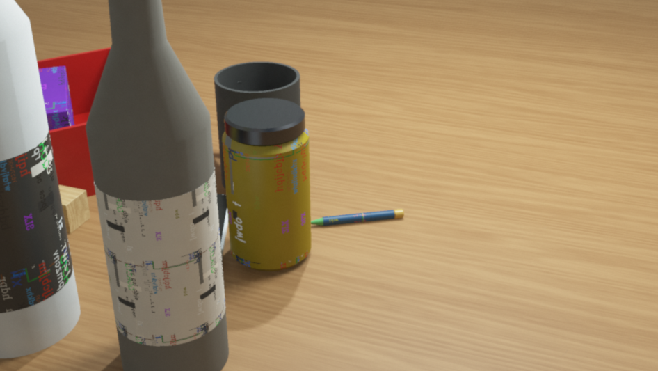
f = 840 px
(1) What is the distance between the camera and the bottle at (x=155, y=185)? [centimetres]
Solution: 50 cm
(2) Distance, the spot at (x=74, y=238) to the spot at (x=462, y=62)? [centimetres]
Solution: 59.8 cm
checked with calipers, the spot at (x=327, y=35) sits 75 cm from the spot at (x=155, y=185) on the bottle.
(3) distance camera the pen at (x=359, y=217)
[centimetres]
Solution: 73.7 cm
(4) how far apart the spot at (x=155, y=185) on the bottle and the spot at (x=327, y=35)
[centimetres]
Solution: 75 cm
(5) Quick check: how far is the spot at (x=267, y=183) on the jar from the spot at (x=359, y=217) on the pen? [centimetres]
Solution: 13.2 cm
